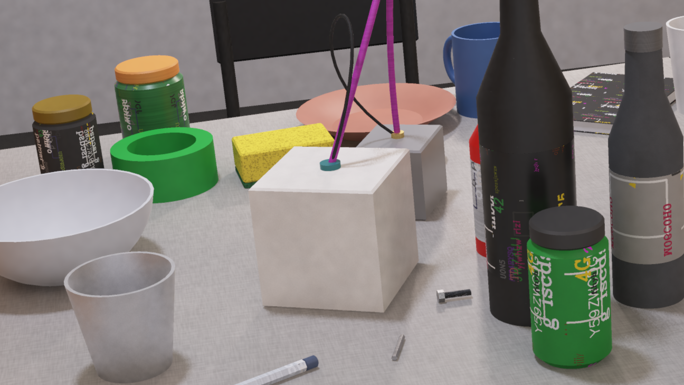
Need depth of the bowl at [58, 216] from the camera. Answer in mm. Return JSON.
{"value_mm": 1443}
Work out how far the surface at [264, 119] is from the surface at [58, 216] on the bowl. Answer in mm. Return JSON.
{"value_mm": 403}
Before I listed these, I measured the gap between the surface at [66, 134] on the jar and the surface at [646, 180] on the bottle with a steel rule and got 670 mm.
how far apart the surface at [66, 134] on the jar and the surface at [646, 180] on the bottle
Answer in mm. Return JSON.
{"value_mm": 670}
